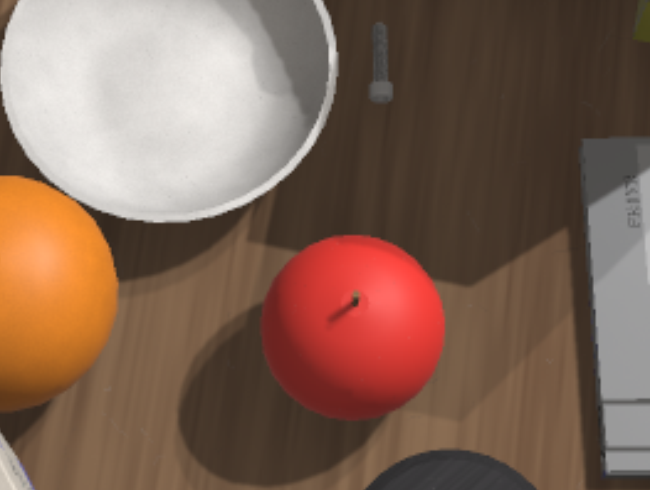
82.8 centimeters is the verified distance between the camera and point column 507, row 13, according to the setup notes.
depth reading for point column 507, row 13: 82.8 centimeters.
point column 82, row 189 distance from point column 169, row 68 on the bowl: 7.8 centimeters.
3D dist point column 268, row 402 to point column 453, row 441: 7.9 centimeters.
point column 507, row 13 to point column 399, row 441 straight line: 20.4 centimeters.
